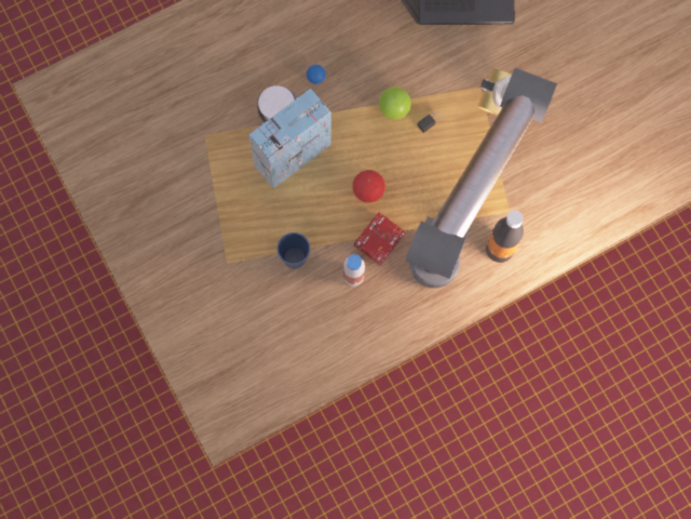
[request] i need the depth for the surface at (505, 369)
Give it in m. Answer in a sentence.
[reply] The distance between the lens and the surface at (505, 369) is 3.33 m.
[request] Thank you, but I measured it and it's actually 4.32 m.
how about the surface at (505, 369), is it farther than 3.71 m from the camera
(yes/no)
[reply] Yes.
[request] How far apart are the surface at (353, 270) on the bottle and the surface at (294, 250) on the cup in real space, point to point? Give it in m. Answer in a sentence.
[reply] In the real scene, the surface at (353, 270) on the bottle and the surface at (294, 250) on the cup are separated by 0.22 m, point to point.
